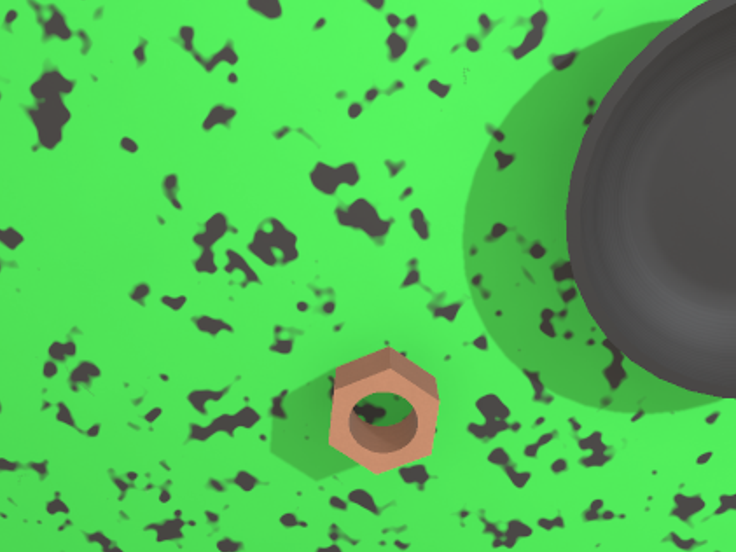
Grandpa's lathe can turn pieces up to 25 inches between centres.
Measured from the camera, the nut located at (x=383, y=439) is 8 inches away.
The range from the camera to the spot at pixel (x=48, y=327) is 8 inches.
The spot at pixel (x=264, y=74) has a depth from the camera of 7 inches.
